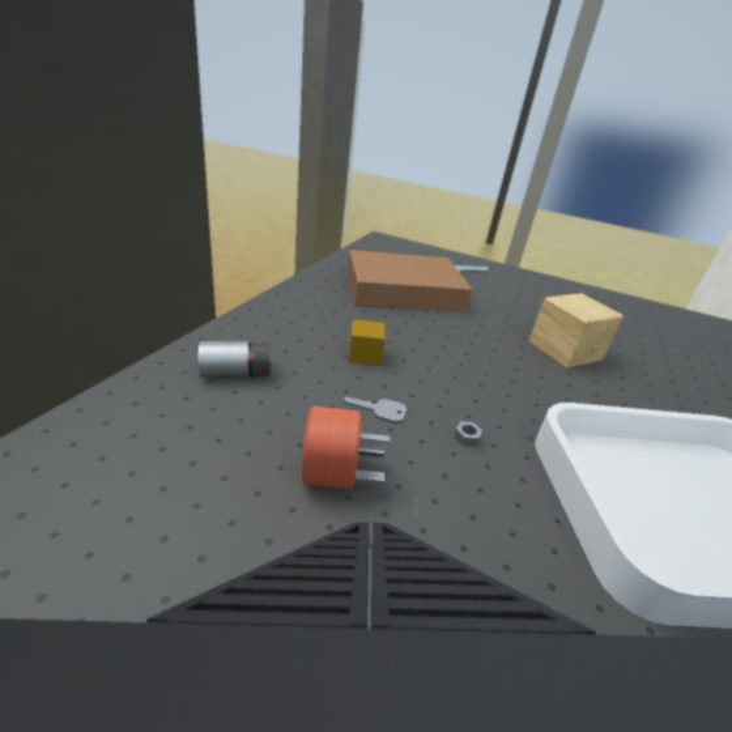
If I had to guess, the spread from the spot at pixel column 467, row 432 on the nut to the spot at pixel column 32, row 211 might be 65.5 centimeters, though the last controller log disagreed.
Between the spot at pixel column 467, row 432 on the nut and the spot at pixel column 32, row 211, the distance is 58.7 centimeters.
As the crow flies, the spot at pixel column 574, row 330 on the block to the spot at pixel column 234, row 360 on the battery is 29 centimeters.
